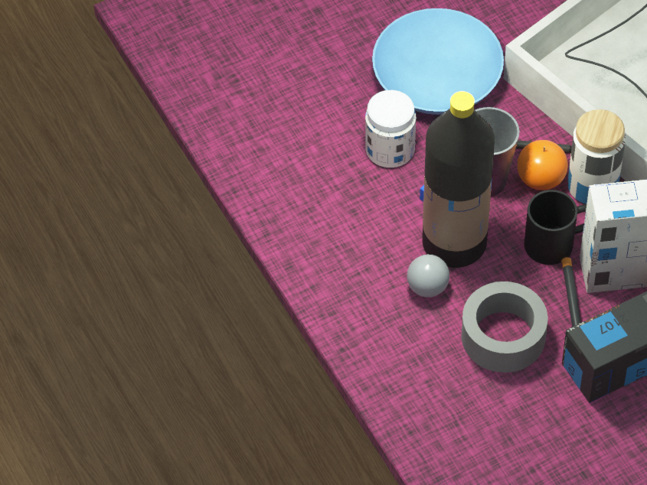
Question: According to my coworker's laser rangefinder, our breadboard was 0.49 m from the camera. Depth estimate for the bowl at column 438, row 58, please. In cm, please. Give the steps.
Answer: Actual span ≈ 17.5 cm
Edges: (388, 25), (488, 93)
Apparent span = √((488 − 388)² + (93 − 25)²) = 121 px
Focal length ≈ 2430 px
Depth = focal length × actual span / apparent span = 2430 × 17.5 / 121 = 351.4 cm
